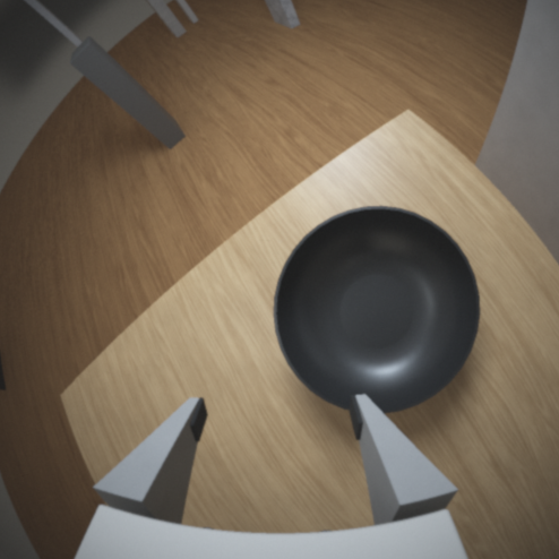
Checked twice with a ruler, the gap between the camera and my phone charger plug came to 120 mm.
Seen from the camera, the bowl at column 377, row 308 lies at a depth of 264 mm.
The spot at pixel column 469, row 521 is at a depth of 181 mm.
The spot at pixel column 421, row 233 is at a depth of 238 mm.
